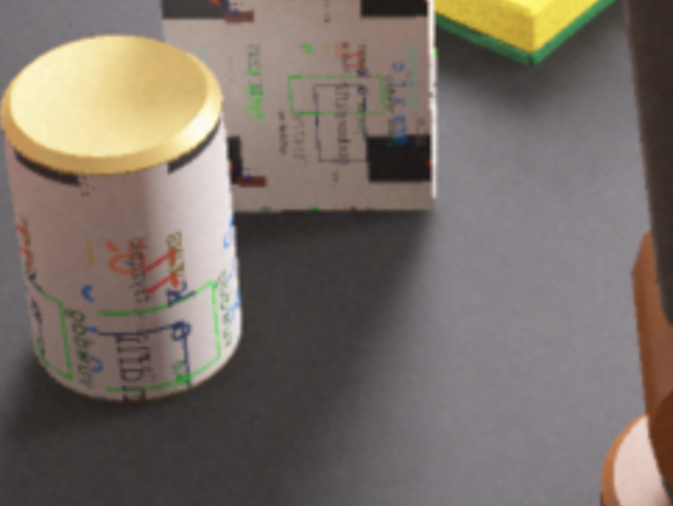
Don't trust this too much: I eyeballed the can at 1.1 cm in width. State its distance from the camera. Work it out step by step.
Physical size ≈ 7.2 cm
Edges: (17, 234), (229, 204)
Size in pixels = √((229 − 17)² + (234 − 204)²) = 214 px
Focal length ≈ 2920 px
Depth = focal length × physical size ÷ size in pixels = 2920 × 7.2 ÷ 214 = 98.2 cm
